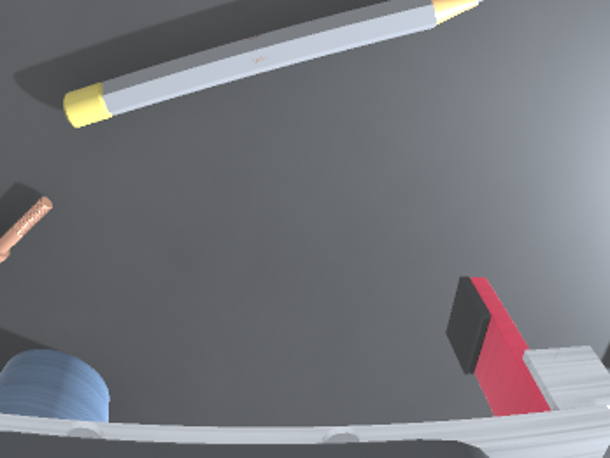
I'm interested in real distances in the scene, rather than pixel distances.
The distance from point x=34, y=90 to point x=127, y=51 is 0.032m.
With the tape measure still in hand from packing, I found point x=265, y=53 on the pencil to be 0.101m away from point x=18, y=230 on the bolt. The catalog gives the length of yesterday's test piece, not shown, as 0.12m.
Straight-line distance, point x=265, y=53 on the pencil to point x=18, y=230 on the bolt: 0.101m.
